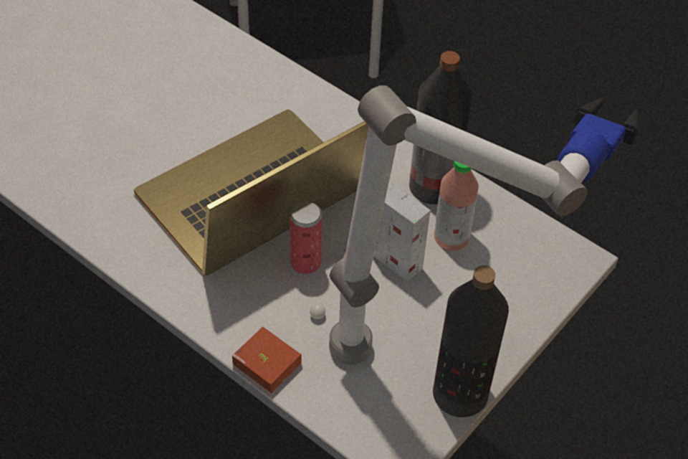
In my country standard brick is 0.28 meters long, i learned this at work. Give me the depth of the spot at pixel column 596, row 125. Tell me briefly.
1.71 meters.
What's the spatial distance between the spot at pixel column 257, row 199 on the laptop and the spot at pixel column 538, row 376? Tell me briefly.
Roughly 1.21 meters in a straight line.
